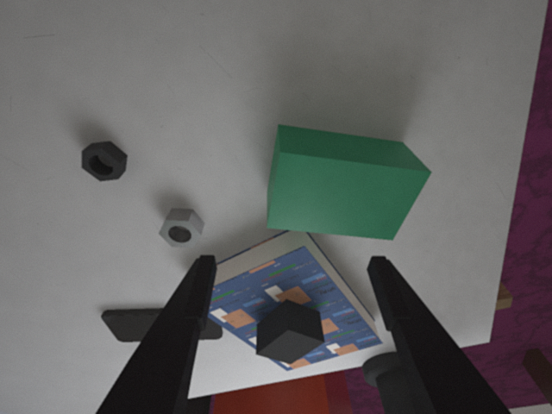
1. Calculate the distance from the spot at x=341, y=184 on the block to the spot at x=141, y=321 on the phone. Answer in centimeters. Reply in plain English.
The spot at x=341, y=184 on the block and the spot at x=141, y=321 on the phone are 30.7 cm apart.
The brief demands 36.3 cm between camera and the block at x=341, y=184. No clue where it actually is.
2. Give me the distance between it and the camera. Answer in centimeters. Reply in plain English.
The distance from the camera to the block at x=341, y=184 is 17.5 cm.
